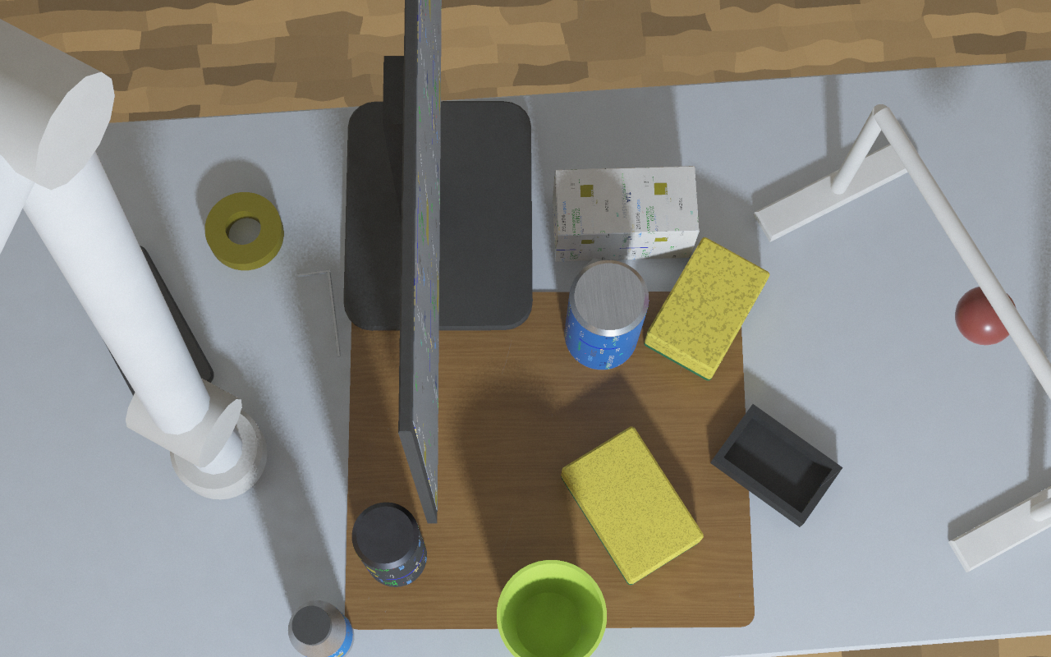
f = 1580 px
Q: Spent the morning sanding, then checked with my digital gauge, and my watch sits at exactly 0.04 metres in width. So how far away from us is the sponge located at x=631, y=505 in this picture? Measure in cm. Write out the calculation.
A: Actual size ≈ 7.6 cm
Endpoints: (593, 528), (668, 481)
Size in the image = sqrt((668 - 593)^2 + (528 - 481)^2) = 89 px
Distance = focal length * actual size / size in the image = 1580 * 7.6 / 89 = 134.9 cm
